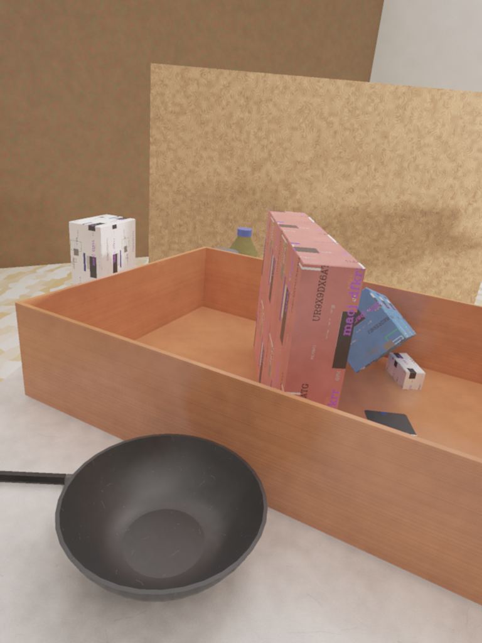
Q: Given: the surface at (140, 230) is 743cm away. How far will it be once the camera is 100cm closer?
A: 643cm.
